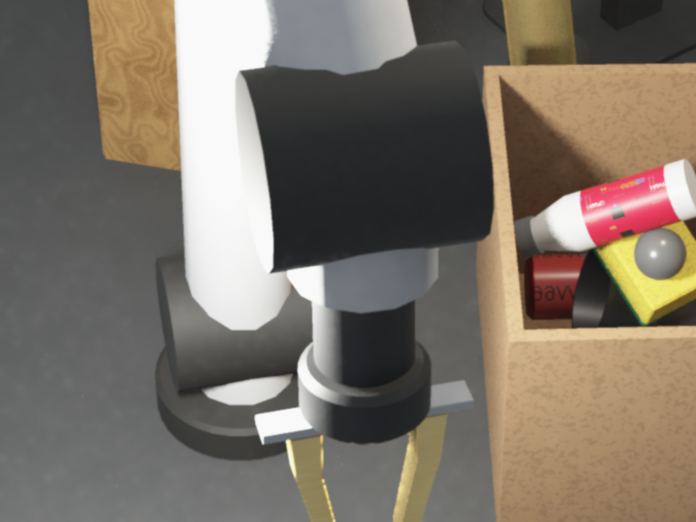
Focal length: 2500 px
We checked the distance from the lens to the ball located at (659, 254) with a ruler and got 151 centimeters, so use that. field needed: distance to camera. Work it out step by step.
Depth ≈ 151.0 cm (from the question)
There's nothing to calculate: the depth is 151.0 cm.
